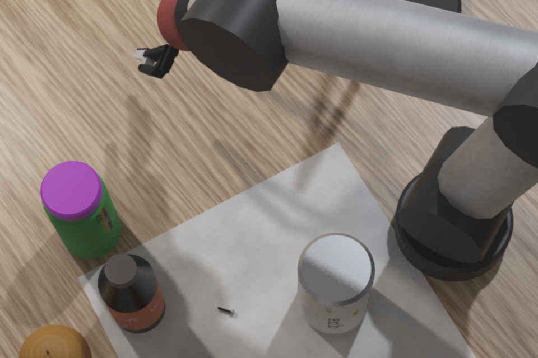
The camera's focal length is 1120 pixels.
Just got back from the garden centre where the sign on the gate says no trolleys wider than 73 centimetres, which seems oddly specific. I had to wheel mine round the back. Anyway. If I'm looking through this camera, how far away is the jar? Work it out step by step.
True size ≈ 6.3 cm
Opposite edges: (51, 223), (110, 196)
Apparent size = √((110 − 51)² + (223 − 196)²) = 65 px
Depth = focal length × true size / apparent size = 1120 × 6.3 / 65 = 108.6 cm
